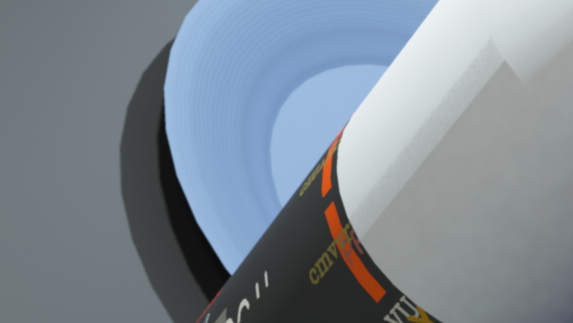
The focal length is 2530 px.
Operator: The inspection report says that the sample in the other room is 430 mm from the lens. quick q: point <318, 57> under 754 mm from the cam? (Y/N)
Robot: N
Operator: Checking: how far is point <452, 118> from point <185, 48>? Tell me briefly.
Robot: Between point <452, 118> and point <185, 48>, the distance is 268 mm.
